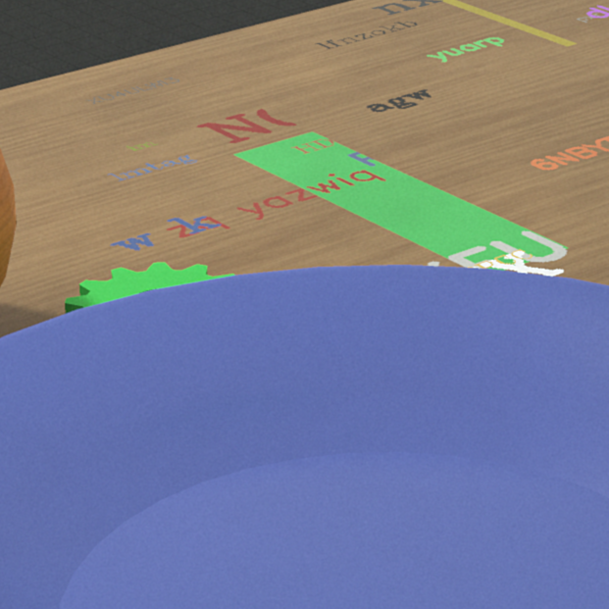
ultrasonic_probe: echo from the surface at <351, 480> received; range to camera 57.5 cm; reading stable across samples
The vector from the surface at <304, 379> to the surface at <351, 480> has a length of 3.7 cm.
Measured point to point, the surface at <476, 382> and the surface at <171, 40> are 276 cm apart.
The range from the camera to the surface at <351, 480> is 57.5 cm.
